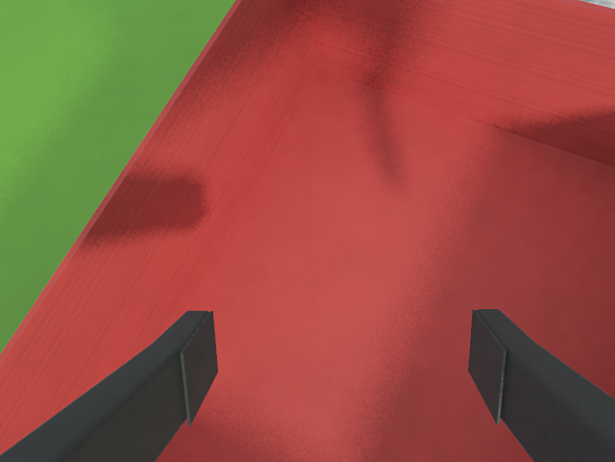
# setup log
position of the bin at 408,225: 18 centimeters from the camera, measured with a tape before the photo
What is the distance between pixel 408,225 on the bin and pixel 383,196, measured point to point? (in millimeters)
18 mm
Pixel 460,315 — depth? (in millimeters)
164 mm.
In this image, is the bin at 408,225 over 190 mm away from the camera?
no
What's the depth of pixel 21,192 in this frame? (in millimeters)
234 mm from the camera.
